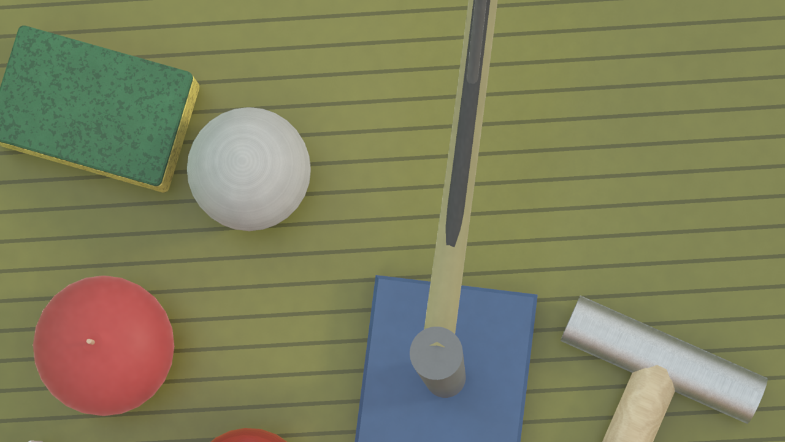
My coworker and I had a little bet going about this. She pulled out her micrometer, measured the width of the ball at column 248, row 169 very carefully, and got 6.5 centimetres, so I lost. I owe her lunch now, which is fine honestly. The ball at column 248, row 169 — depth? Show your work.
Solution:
True span = 6.5 cm (as stated)
Opposite edges: (205, 212), (292, 125)
Span in the image = √((292 − 205)² + (212 − 125)²) = 123 px
Focal length ≈ 2150 px
Depth = focal length × true span ÷ span in the image = 2150 × 6.5 ÷ 123 = 113.6 cm
